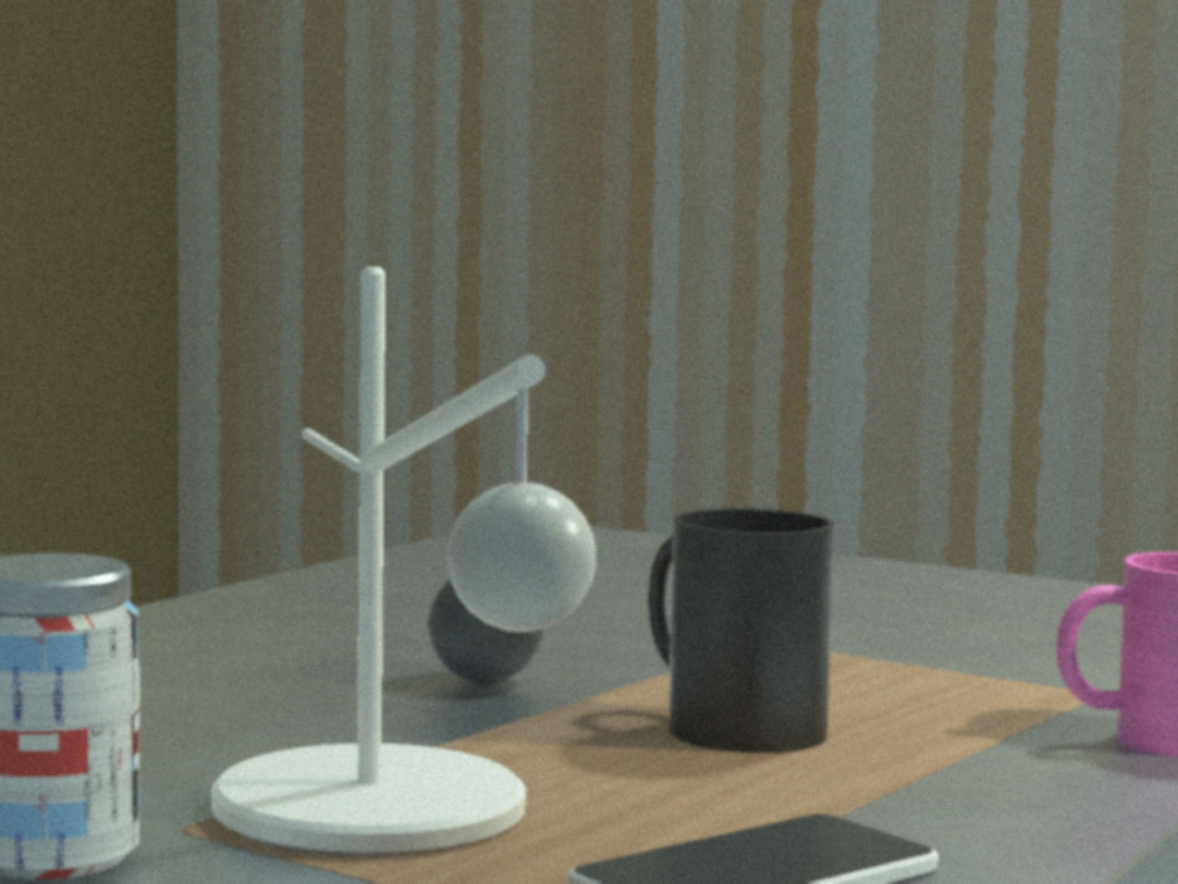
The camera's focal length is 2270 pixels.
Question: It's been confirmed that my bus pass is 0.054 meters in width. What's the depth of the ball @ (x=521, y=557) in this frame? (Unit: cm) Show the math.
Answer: Physical size ~ 5.5 cm
Endpoints: (448, 557), (595, 557)
Size in pixels = 595 - 448 = 147 px
Depth = focal length * physical size / size in pixels = 2270 * 5.5 / 147 = 84.9 cm
